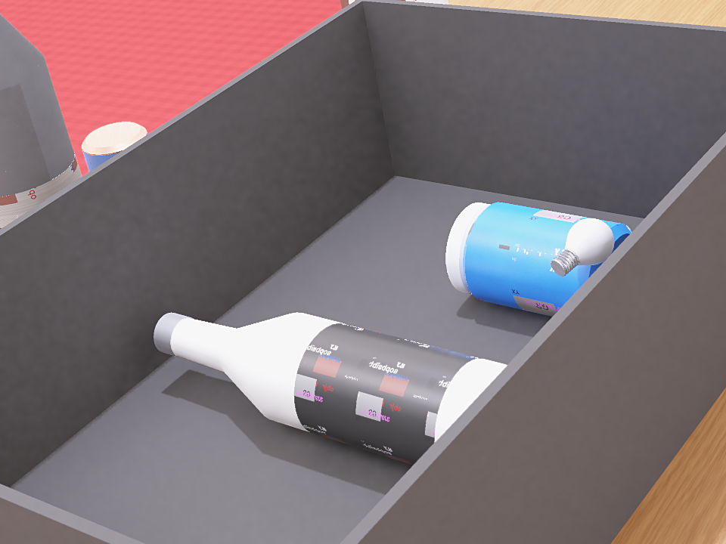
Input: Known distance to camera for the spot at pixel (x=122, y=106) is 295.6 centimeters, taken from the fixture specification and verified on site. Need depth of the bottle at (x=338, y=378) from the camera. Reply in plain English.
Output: The bottle at (x=338, y=378) sits 66.2 centimeters from the camera.
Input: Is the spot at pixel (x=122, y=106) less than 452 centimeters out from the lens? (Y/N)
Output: Y
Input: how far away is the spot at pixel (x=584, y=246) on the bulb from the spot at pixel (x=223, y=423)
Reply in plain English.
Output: The 3D distance between the spot at pixel (x=584, y=246) on the bulb and the spot at pixel (x=223, y=423) comes to 21.1 centimeters.
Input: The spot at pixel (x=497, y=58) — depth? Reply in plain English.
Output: Along the camera's viewing axis, the spot at pixel (x=497, y=58) is 84.2 centimeters out.
